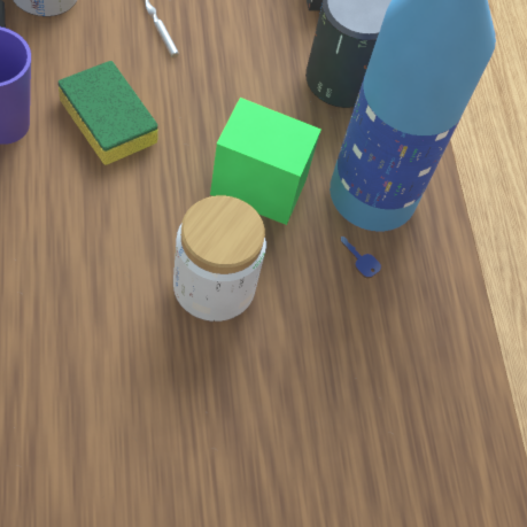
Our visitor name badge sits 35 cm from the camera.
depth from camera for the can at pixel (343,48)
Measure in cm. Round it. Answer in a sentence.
Relative to the camera, the can at pixel (343,48) sits at a depth of 88 cm.
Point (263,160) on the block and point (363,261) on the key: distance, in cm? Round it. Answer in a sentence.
As the crow flies, point (263,160) on the block to point (363,261) on the key is 14 cm.
